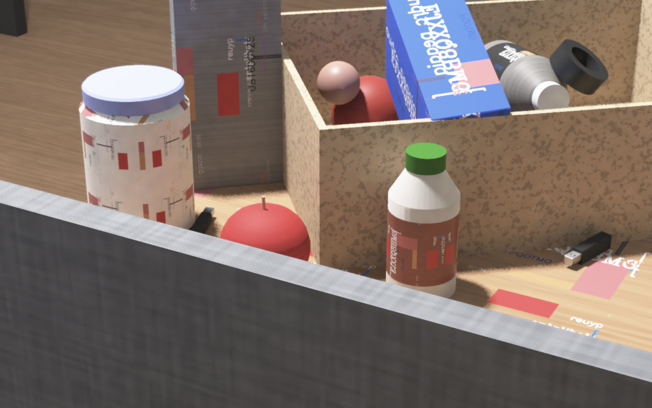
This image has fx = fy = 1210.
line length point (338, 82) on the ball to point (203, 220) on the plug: 18.7 cm
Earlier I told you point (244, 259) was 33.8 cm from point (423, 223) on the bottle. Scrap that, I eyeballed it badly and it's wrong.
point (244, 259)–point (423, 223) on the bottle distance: 36.6 cm
